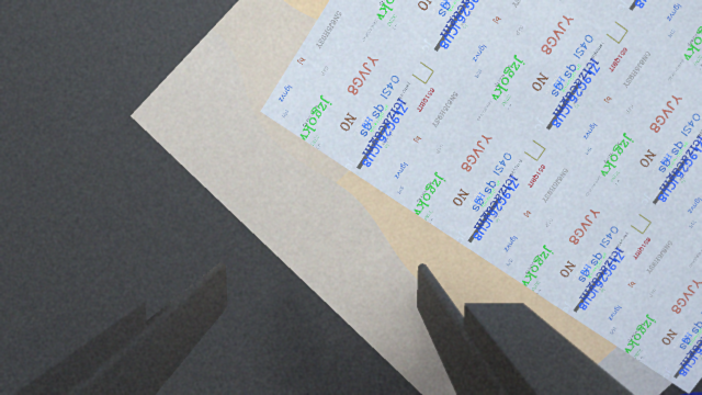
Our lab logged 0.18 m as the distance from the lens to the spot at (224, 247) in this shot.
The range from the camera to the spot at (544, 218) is 0.18 m.
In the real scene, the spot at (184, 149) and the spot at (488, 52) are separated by 0.166 m, point to point.
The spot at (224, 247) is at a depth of 0.18 m.
